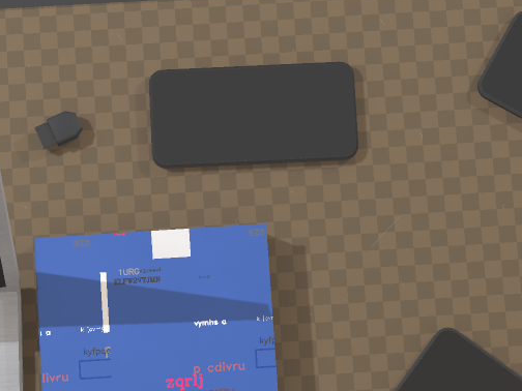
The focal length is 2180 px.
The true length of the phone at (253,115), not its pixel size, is 0.14 metres.
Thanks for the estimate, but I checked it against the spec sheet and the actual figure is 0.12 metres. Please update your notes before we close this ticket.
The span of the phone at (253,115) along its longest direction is 0.12 metres.
